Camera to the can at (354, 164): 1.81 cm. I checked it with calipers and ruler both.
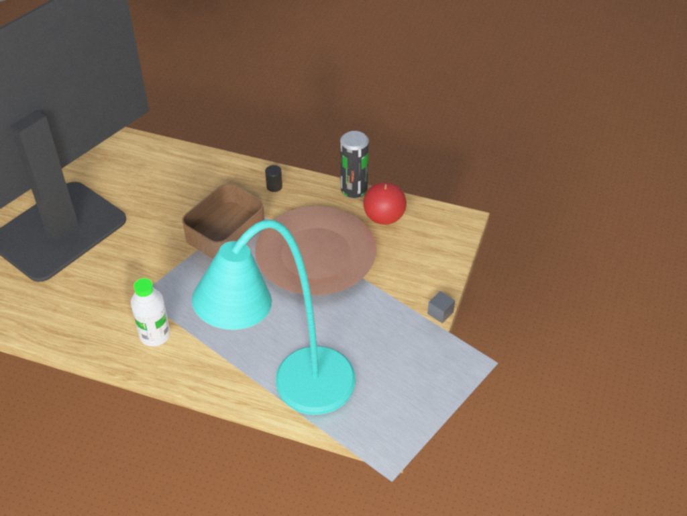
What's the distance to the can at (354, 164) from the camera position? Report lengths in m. 1.81 cm can't be right. It looks like about 1.81 metres.
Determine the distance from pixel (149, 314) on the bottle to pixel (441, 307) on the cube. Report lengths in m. 0.49 metres.
